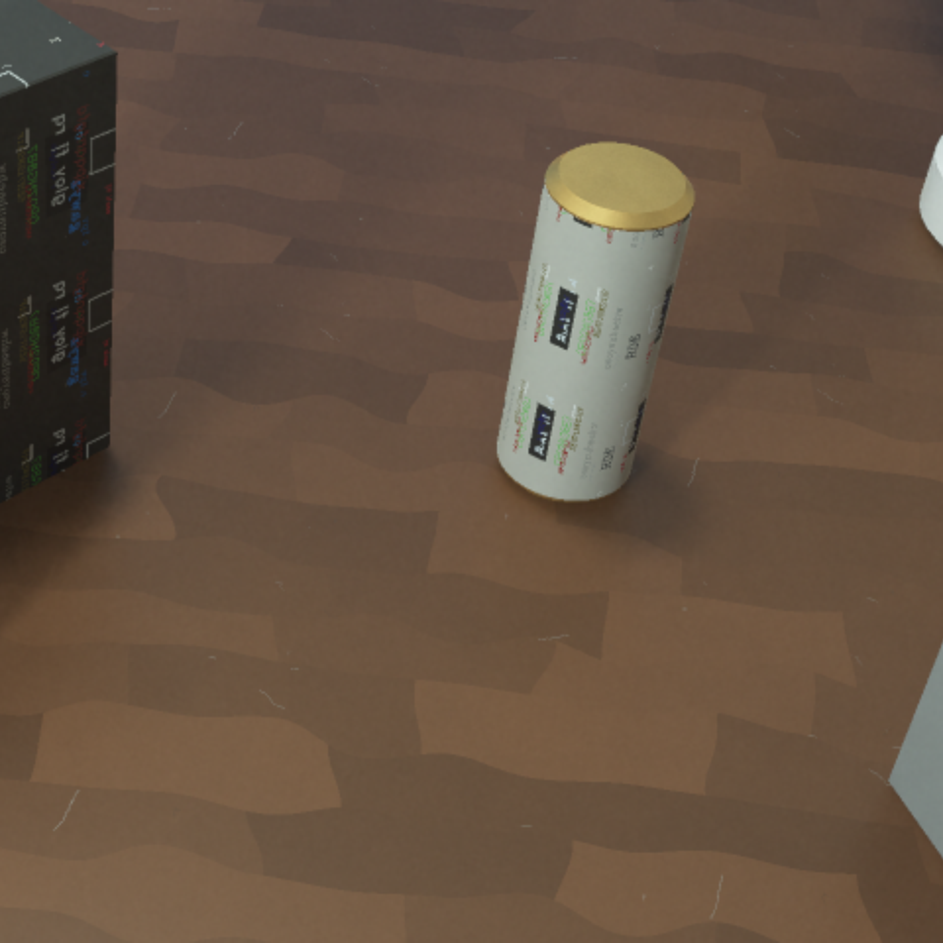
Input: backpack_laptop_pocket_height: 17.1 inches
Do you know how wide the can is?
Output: Approximately 2 inches.
